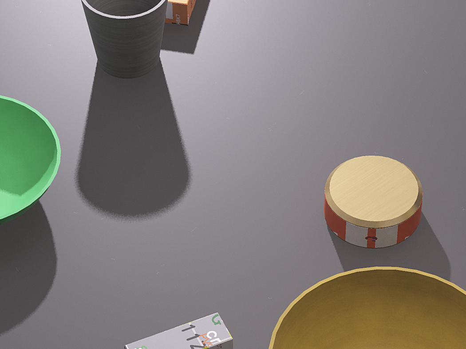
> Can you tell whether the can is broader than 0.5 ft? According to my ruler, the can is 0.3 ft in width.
Nope
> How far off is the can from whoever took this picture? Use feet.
That's 6.3 ft.
